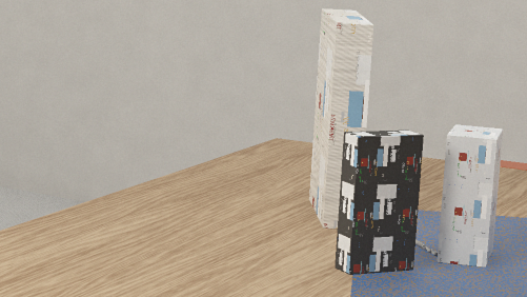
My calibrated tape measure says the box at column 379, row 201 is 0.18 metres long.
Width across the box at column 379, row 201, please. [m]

0.1 metres.

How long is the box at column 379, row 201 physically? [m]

0.18 metres.

